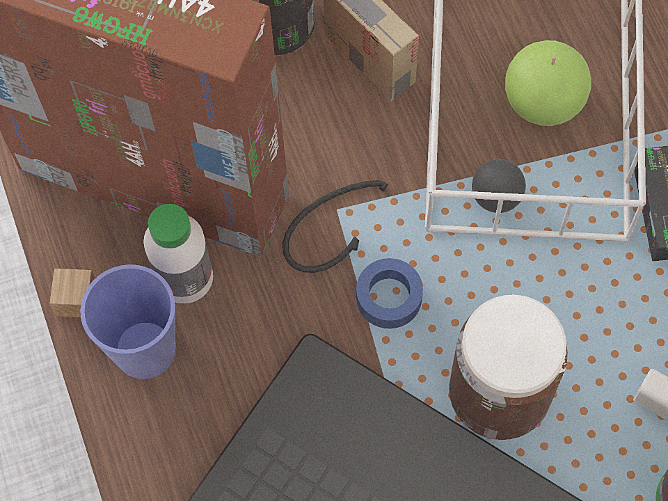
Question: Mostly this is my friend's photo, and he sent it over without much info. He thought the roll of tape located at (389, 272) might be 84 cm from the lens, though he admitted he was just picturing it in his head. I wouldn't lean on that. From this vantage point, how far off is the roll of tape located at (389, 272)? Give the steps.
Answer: Physical size ≈ 5.1 cm
Edges: (356, 293), (422, 293)
Apparent size = 422 - 356 = 66 px
Focal length ≈ 1480 px
Depth = focal length * physical size / apparent size = 1480 * 5.1 / 66 = 114.4 cm
